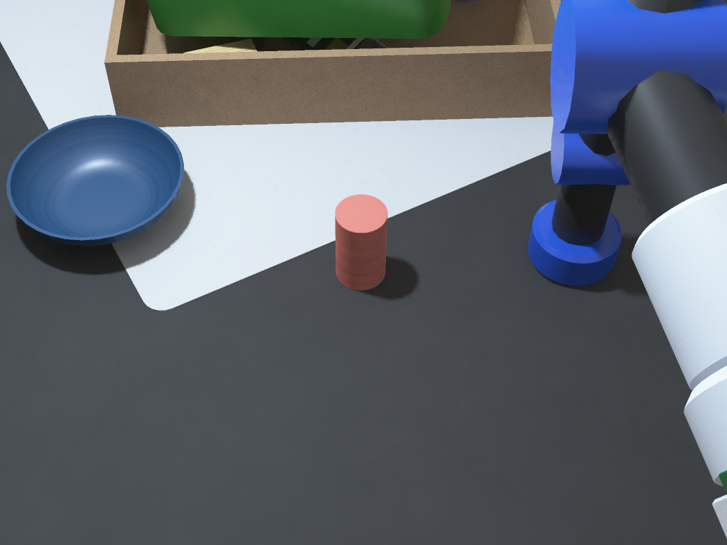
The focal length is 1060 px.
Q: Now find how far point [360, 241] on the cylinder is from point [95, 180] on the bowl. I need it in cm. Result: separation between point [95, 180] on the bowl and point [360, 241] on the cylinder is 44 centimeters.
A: 44 cm
